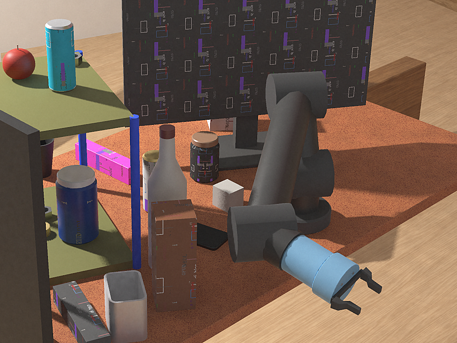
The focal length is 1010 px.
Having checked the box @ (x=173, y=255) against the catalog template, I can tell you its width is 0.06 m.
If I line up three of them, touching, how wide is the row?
Going by the figure you gave, it's 0.18 m.

